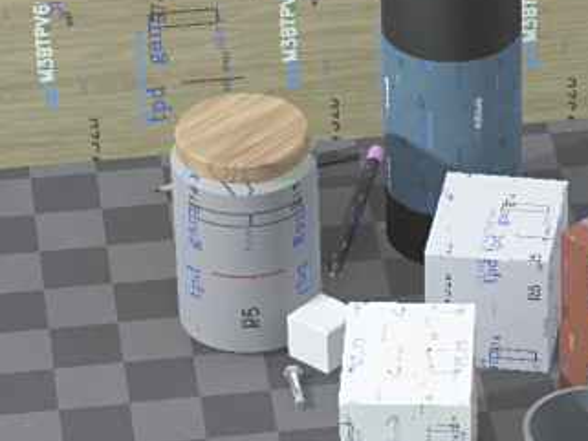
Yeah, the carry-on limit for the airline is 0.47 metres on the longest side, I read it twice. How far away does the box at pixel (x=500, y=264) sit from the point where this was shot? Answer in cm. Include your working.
True size ≈ 12.1 cm
Edges: (486, 367), (501, 176)
Size in the image = √((501 - 486)² + (367 - 176)²) = 192 px
Focal length ≈ 4460 px
Distance from the camera = focal length · true size / size in the image = 4460 · 12.1 / 192 = 281.1 cm
